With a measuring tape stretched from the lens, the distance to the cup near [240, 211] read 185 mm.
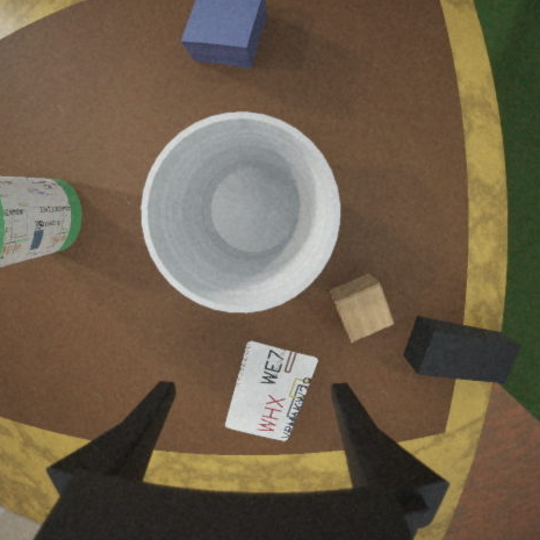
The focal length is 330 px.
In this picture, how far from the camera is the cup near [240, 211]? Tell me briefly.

185 mm from the camera.

